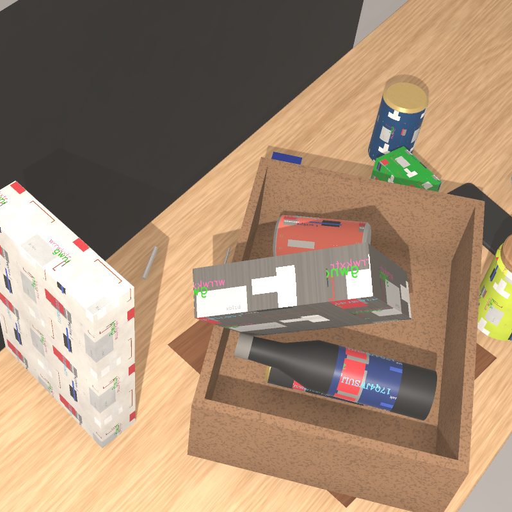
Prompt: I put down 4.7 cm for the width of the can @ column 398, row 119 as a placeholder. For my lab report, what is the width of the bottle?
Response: roughly 5.8 cm

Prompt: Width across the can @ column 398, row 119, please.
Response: roughly 6.5 cm

